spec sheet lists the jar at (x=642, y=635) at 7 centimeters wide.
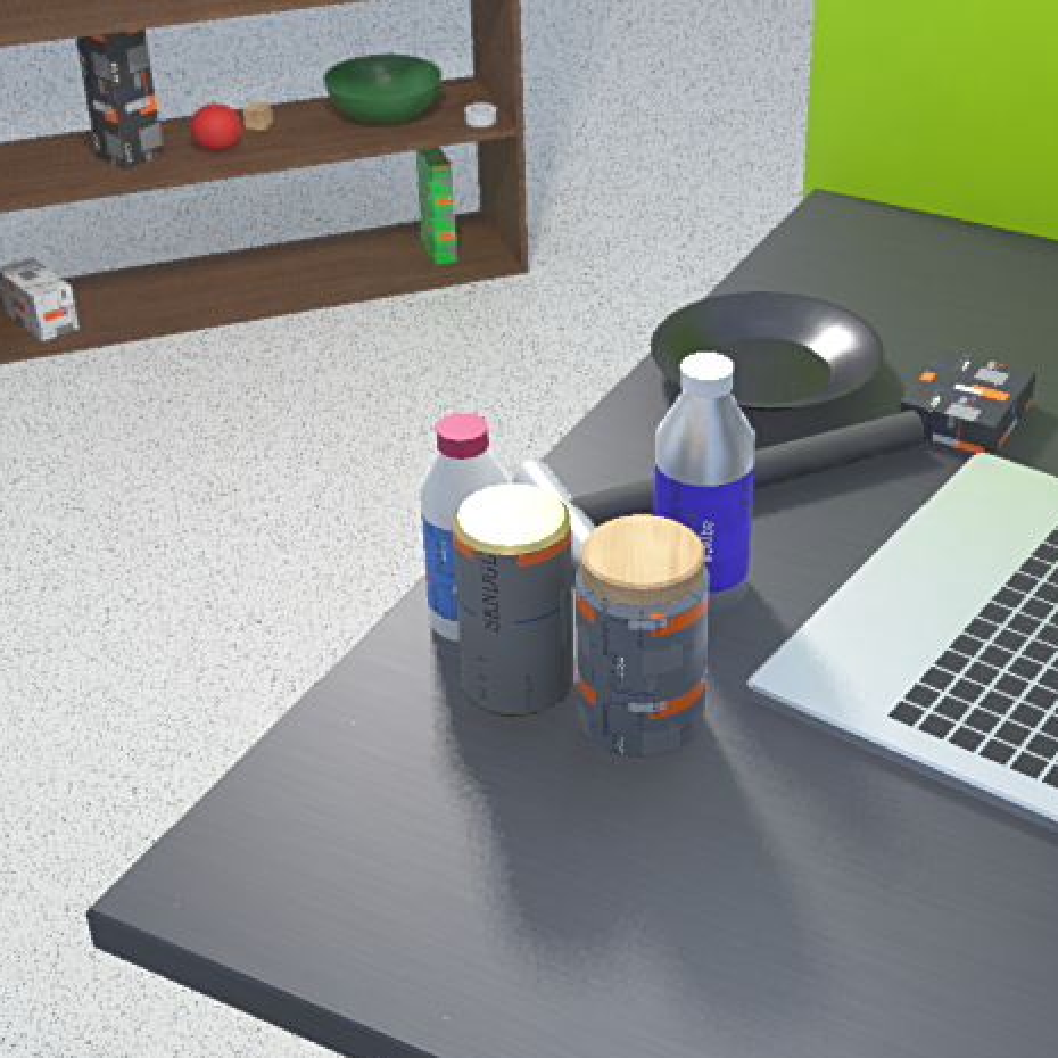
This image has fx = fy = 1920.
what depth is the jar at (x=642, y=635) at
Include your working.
Real size = 7.0 cm (given)
Edges: (576, 637), (706, 637)
Size in the image = 706 - 576 = 130 px
Depth = focal length · real size / size in the image = 1920 · 7.0 / 130 = 103.4 cm
